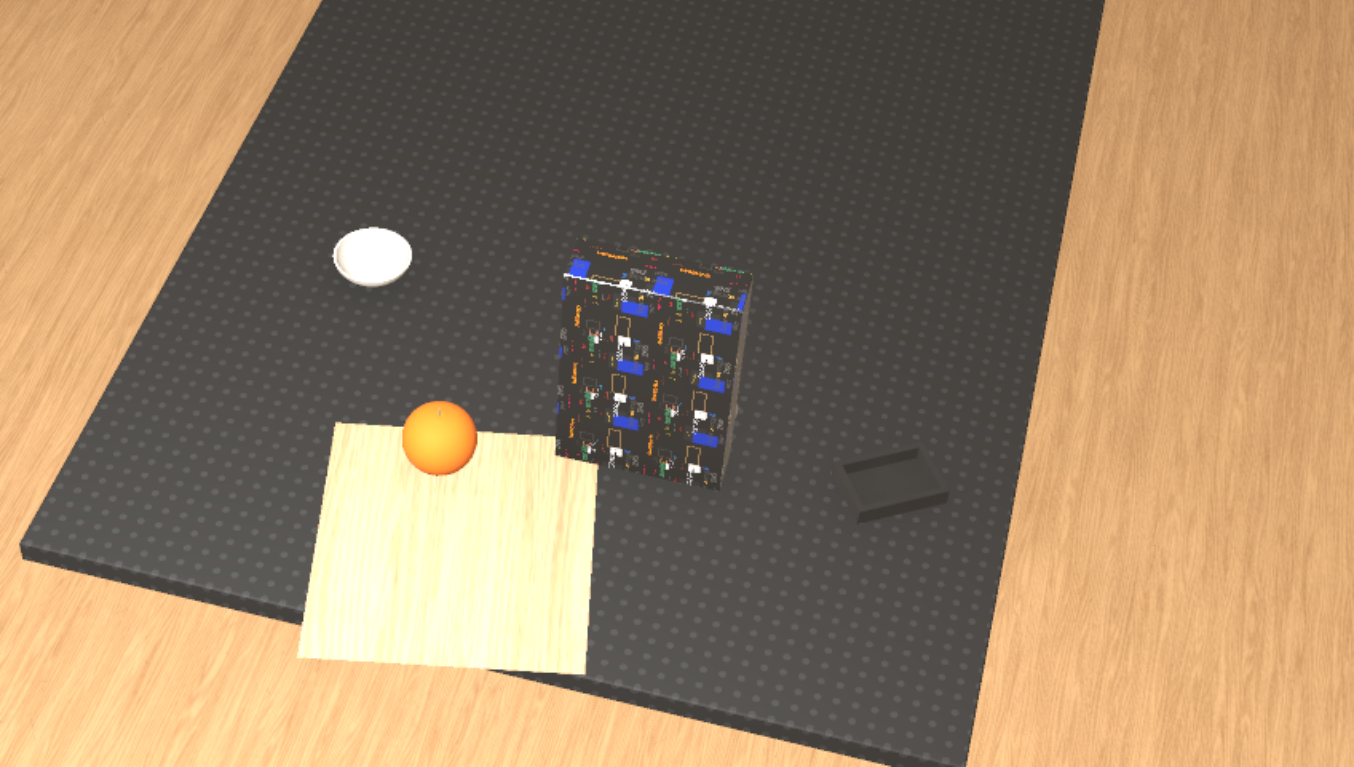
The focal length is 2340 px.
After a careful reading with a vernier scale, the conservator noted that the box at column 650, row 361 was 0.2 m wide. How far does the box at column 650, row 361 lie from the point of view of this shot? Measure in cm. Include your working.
Real size = 20.0 cm, as given
Endpoints: (560, 352), (739, 376)
Apparent size = sqrt((739 - 560)^2 + (376 - 352)^2) = 181 px
Depth = focal length * real size / apparent size = 2340 * 20.0 / 181 = 258.6 cm
